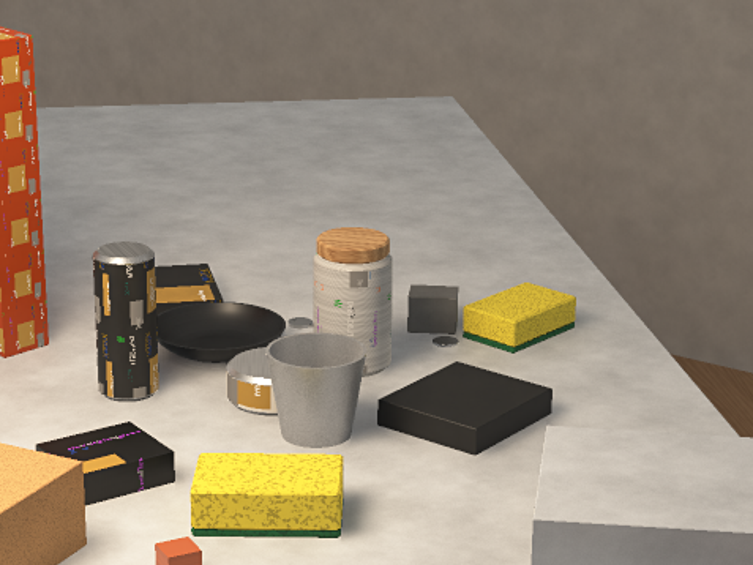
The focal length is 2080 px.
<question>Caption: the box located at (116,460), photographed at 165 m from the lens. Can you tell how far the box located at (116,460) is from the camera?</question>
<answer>It looks closer to 165 cm, so I'd double-check that 165 m.</answer>
